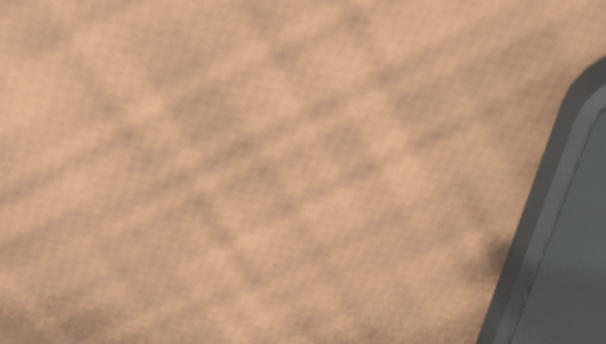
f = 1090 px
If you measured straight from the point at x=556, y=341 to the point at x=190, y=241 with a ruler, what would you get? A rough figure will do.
6 cm
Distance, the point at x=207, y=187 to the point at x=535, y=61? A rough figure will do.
5 cm
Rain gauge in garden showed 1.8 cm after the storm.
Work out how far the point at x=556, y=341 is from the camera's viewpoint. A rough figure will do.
19 cm
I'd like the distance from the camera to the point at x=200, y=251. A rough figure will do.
18 cm
